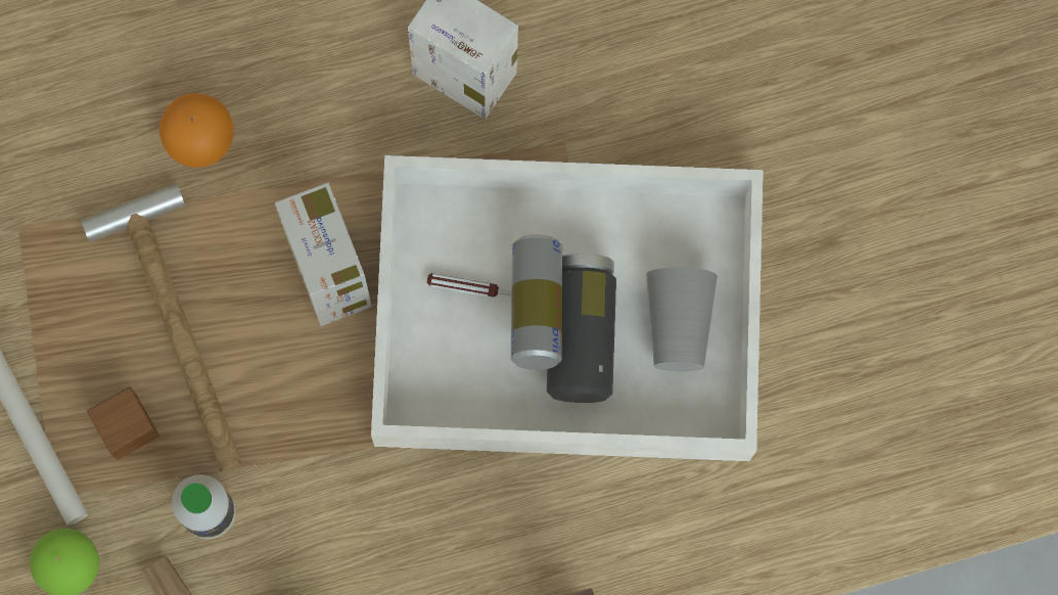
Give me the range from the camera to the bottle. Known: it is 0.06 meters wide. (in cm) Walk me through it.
True size = 6.0 cm (your figure)
Opposite edges: (184, 526), (223, 487)
Apparent size = sqrt((223 - 184)**2 + (526 - 487)**2) = 55 px
Focal length ~ 2510 px
Depth = focal length * true size / apparent size = 2510 * 6.0 / 55 = 273.8 cm
